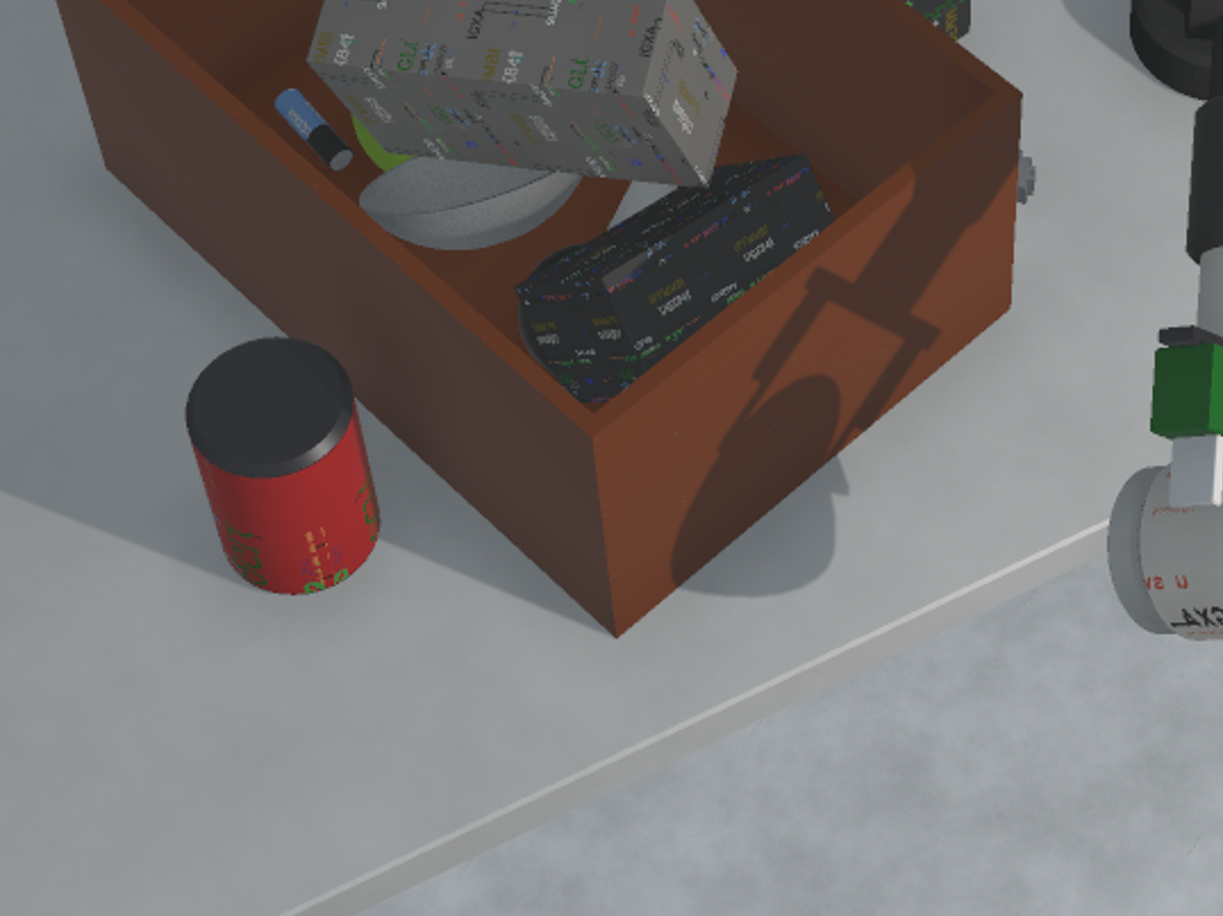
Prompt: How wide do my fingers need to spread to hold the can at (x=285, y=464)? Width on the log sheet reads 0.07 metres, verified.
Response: 0.07 metres

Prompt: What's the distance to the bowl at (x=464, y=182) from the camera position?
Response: ~1.65 metres

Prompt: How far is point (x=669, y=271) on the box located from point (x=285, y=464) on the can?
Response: ~0.19 metres

